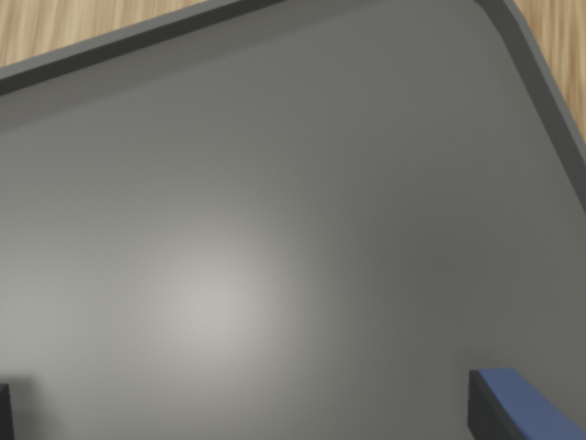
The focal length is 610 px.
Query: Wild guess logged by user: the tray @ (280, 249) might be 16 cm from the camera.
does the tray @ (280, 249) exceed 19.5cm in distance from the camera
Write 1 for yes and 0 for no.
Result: 0
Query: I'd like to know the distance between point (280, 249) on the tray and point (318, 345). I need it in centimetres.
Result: 2.5
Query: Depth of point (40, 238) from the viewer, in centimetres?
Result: 14.1
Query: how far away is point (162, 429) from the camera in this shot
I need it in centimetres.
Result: 14
